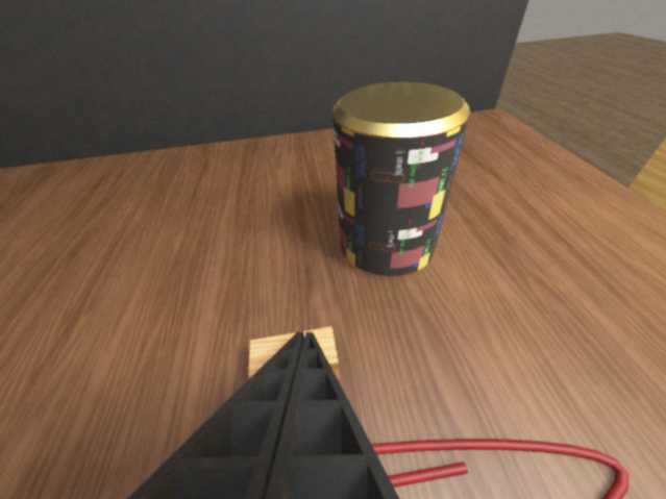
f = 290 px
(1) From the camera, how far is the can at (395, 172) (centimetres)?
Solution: 15.1 cm
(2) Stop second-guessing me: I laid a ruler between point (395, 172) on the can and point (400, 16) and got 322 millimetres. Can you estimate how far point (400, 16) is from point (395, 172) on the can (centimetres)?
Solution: 32.2 cm
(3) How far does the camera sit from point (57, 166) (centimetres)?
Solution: 37.7 cm
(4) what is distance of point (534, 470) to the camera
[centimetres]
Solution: 13.1 cm
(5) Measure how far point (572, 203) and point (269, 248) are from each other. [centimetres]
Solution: 26.9 cm
